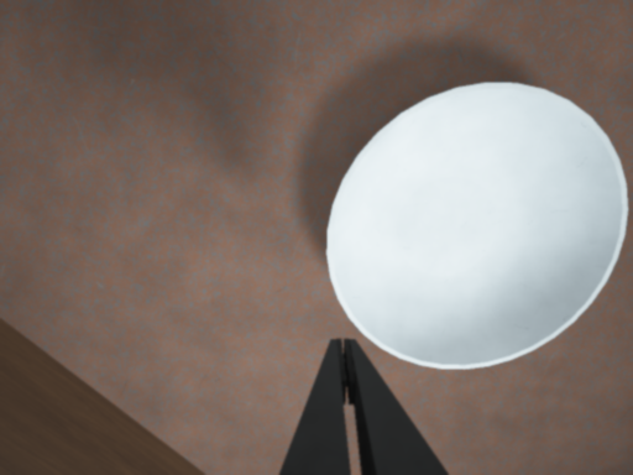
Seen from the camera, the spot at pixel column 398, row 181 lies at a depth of 21.2 cm.
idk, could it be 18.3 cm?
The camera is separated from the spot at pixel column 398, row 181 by 21.2 cm.
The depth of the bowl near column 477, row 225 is 22.3 cm.
